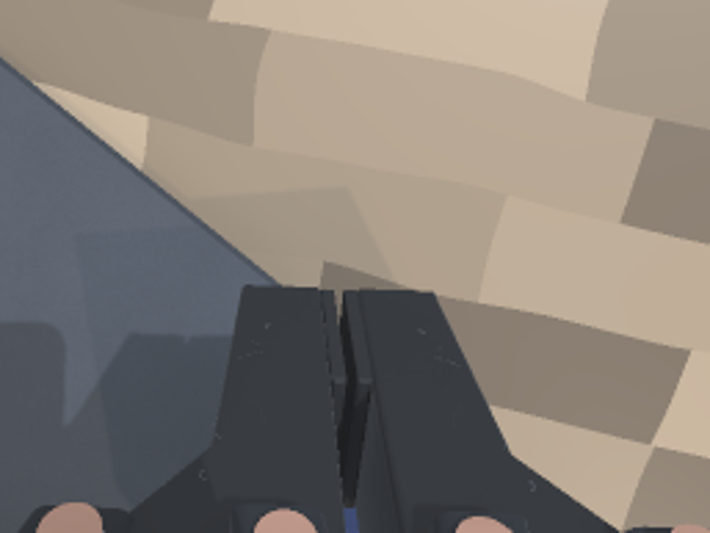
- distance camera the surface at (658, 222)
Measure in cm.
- The distance between the lens and the surface at (658, 222) is 13.5 cm.
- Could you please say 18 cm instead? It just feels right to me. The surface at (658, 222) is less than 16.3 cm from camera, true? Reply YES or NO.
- YES
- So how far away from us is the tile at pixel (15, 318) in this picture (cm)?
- The depth of the tile at pixel (15, 318) is 13.6 cm.
